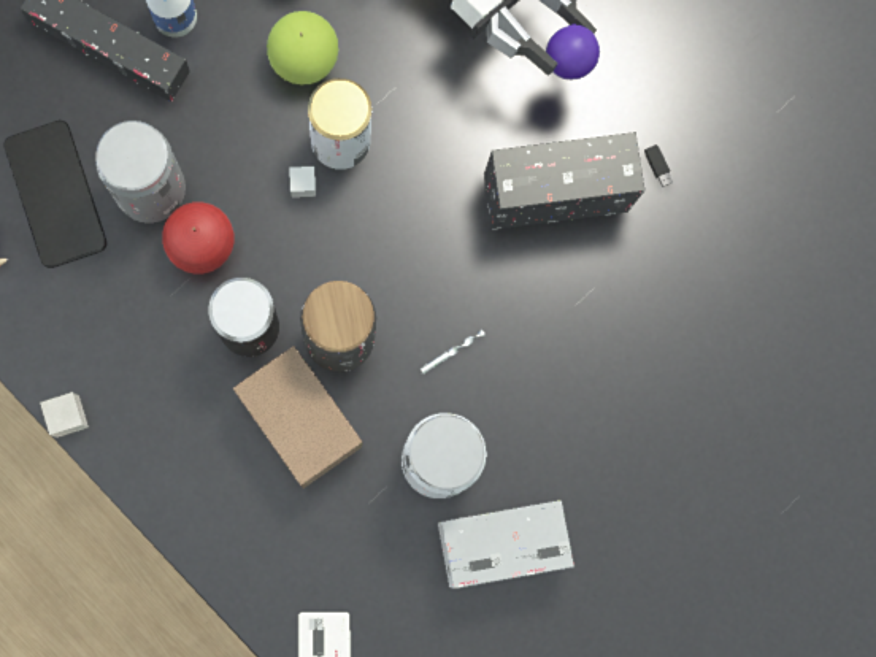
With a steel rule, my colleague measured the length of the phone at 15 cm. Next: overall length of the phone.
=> Using the given value, 15 cm.
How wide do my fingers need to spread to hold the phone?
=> 7 cm wide.
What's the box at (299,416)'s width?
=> 7 cm
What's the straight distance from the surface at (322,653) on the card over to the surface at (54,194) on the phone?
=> It comes to 56 cm.
